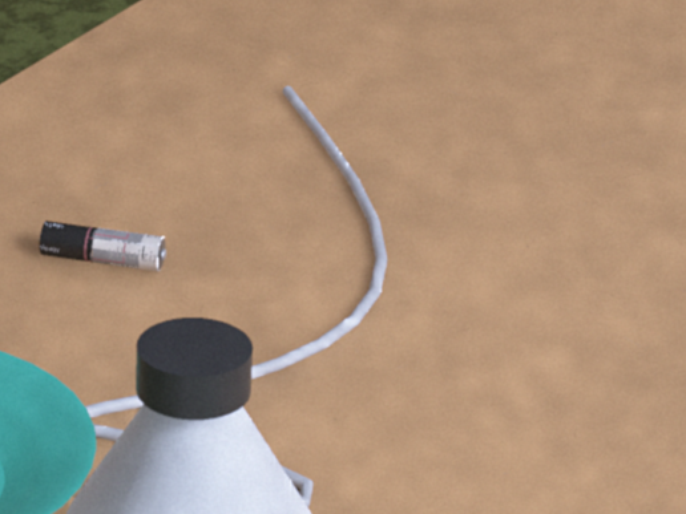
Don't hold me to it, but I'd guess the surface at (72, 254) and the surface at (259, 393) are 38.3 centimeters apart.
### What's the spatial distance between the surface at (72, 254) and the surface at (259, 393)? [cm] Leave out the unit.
12.2

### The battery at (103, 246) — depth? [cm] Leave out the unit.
109.9

